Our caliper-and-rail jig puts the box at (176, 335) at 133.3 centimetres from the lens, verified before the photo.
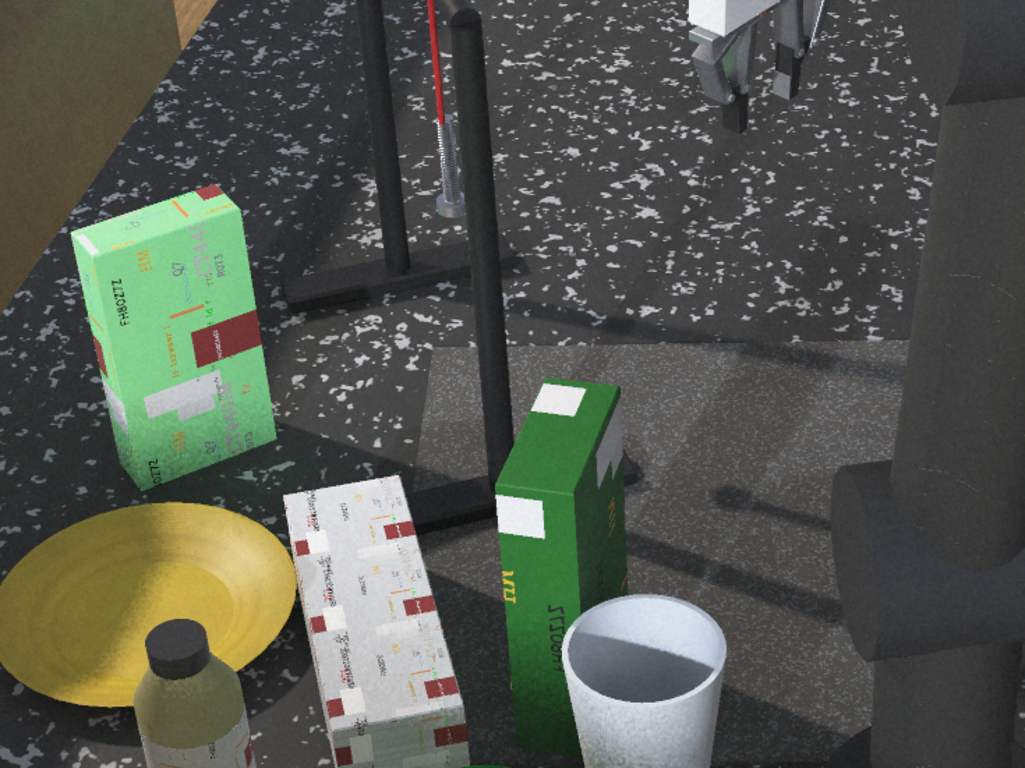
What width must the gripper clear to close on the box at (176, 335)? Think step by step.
Depth ≈ 133.3 cm (from the question)
Opposite edges: (96, 355), (257, 320)
Size in the image = √((257 - 96)² + (355 - 320)²) = 165 px
Focal length ≈ 2220 px
Real size = depth × size in the image / focal length = 133.3 × 165 / 2220 = 9.9 cm
